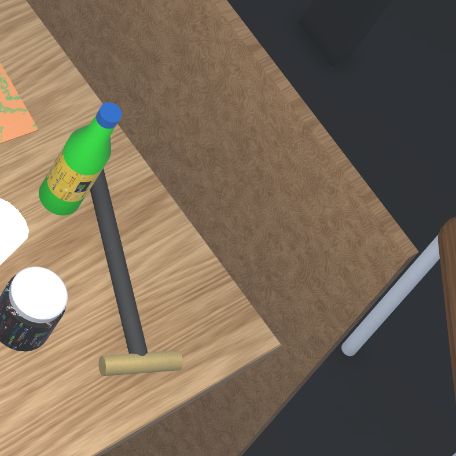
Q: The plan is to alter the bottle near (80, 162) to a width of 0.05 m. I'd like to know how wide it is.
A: Just about 0.06 m.
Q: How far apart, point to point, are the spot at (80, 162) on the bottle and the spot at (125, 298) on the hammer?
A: roughly 0.2 m
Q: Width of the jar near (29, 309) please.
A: Approximately 0.08 m.
